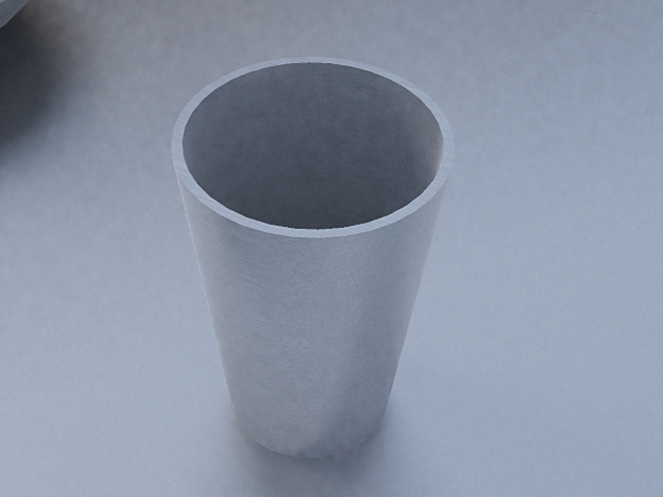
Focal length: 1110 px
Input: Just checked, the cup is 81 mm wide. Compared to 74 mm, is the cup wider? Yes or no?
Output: yes
